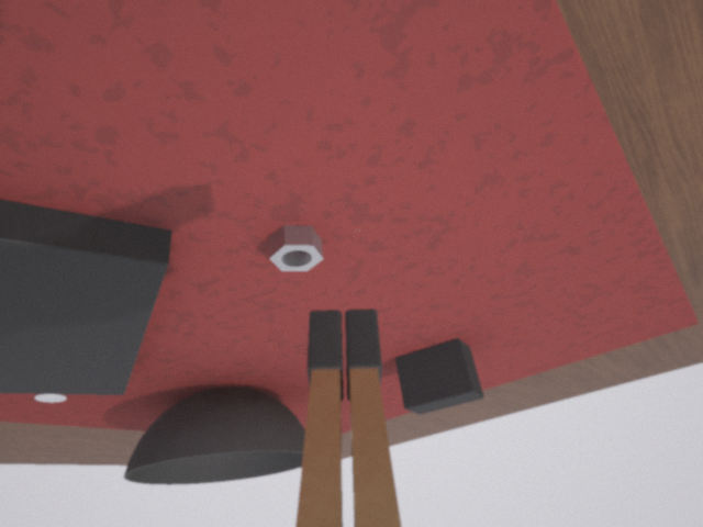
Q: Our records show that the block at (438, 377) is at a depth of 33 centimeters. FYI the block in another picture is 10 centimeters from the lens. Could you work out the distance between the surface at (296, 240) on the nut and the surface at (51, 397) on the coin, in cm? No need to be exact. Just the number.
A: 27
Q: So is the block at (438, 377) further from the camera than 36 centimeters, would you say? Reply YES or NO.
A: NO
